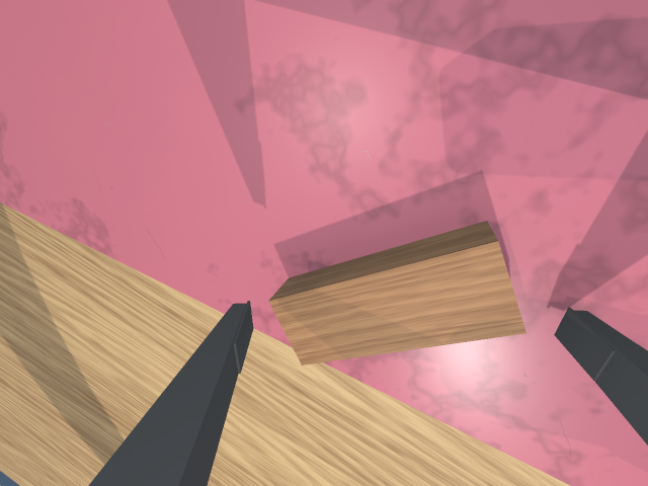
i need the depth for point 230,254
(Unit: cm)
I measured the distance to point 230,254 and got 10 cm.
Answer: 10
